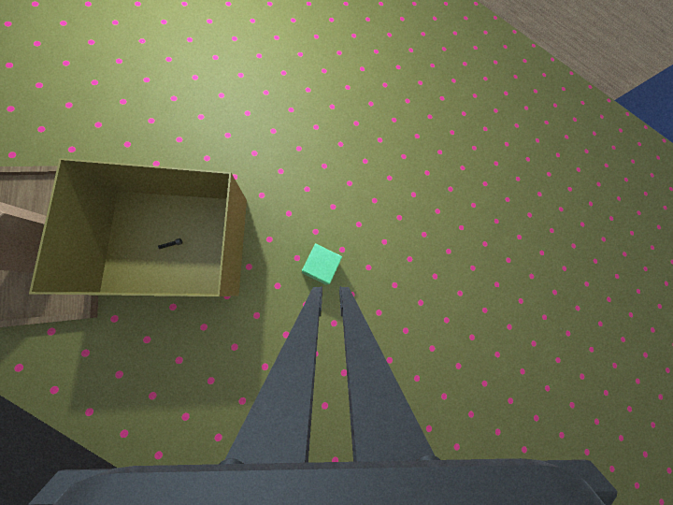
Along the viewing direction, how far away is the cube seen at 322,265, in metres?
around 0.342 meters
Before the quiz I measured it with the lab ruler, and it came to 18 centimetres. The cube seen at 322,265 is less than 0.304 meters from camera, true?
yes
